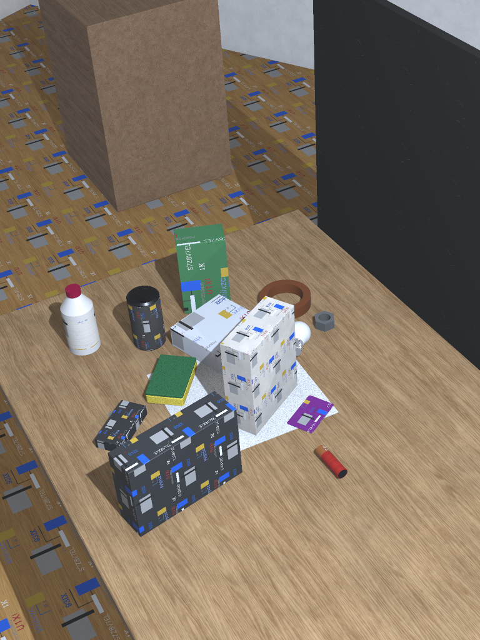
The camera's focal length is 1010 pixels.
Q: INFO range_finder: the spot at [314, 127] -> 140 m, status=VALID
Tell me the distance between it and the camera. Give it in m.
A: That 140 m doesn't fit this picture. I'd estimate 4.13 m.
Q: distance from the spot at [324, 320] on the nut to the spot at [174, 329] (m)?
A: 0.31 m
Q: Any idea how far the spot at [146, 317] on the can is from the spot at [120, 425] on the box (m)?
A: 0.24 m
